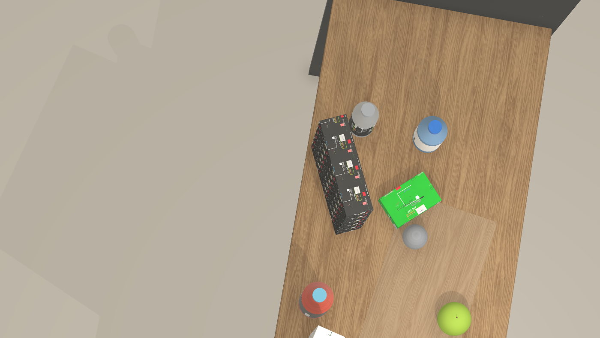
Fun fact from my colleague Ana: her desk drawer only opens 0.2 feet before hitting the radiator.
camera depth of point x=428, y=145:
11.9 feet
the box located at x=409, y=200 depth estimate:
12 feet
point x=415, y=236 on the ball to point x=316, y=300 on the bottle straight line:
1 foot
